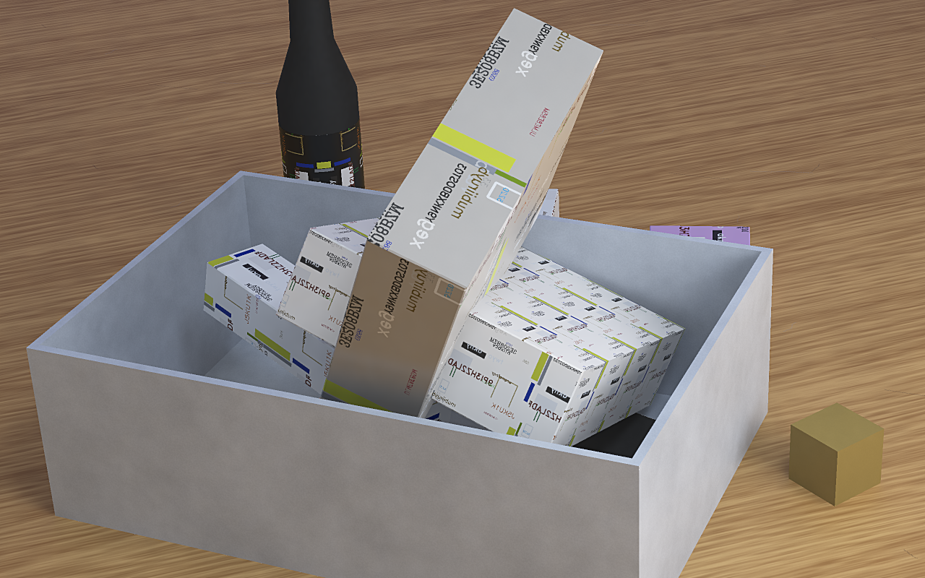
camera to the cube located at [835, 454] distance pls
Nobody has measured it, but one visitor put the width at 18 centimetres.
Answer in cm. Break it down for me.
True size: about 5.5 cm
Endpoints: (790, 452), (881, 456)
Apparent size = sqrt((881 - 790)^2 + (456 - 452)^2) = 91 px
Focal length: about 1960 px
Depth = focal length * true size / apparent size = 1960 * 5.5 / 91 = 118.5 cm
